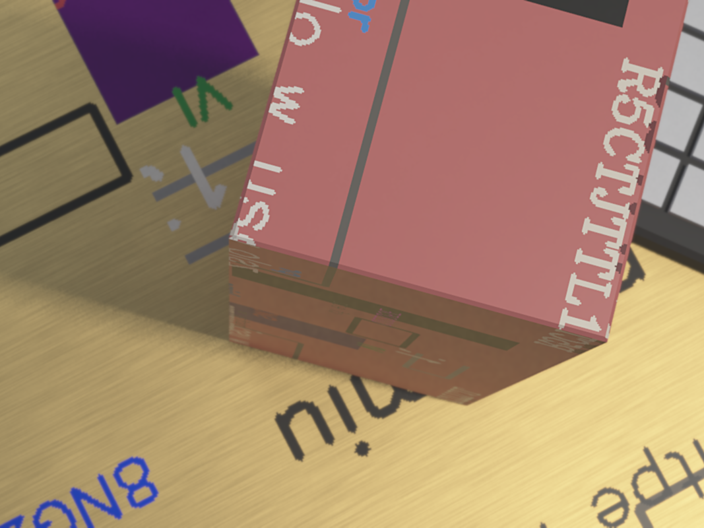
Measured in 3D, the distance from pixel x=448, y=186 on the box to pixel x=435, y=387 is 16.1 cm.
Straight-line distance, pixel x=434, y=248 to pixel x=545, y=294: 2.3 cm.
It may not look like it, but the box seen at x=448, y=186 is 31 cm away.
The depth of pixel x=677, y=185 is 49.3 cm.
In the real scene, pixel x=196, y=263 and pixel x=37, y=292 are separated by 4.9 cm, point to point.
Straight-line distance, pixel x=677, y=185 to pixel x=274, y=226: 22 cm.
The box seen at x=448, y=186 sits 31 cm from the camera.
